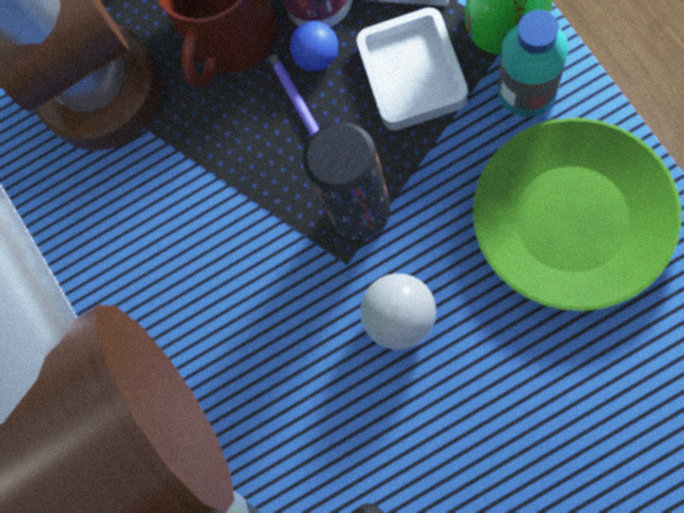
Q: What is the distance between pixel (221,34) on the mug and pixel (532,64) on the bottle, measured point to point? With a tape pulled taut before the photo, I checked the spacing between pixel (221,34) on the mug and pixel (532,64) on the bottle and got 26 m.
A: I think there's been a mix-up: it looks like 26.2 centimeters, not 26 m.
